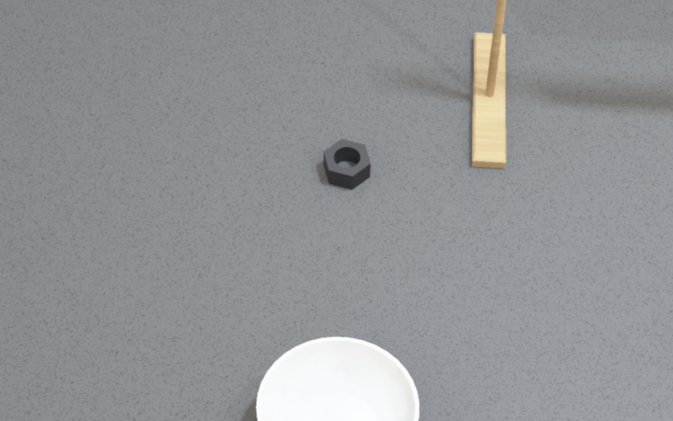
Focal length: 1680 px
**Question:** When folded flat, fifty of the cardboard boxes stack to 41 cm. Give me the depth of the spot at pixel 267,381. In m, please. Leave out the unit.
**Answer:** 1.34

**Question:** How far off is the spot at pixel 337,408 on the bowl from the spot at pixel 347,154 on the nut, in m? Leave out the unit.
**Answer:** 0.26

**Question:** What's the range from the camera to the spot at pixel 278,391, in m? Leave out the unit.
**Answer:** 1.36

